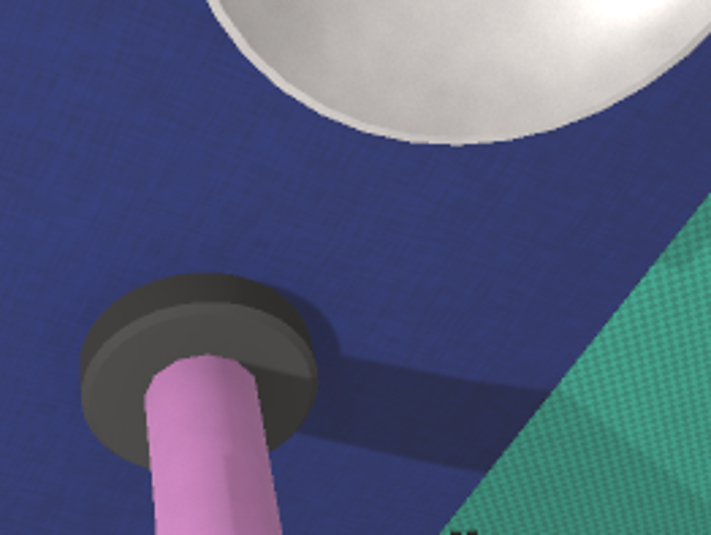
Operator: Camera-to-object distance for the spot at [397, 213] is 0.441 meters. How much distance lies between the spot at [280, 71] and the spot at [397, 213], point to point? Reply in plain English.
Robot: It comes to 0.085 meters.
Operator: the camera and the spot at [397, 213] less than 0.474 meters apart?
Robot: Yes.
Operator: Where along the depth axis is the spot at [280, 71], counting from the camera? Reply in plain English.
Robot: The depth is 0.369 meters.
